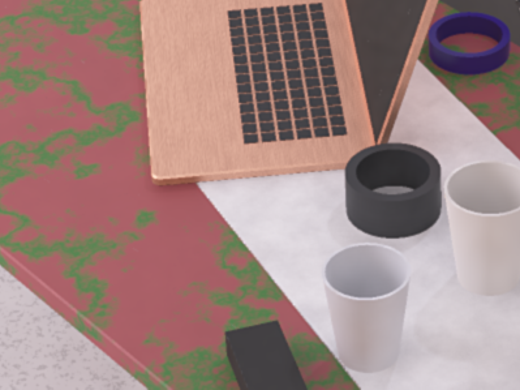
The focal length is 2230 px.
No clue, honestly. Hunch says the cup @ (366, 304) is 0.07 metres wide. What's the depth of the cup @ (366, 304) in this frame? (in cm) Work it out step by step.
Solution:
Physical size ~ 7.0 cm
Opposite edges: (329, 307), (404, 307)
Size in the image = 404 - 329 = 75 px
Distance from the camera = focal length * physical size / size in the image = 2230 * 7.0 / 75 = 208.1 cm
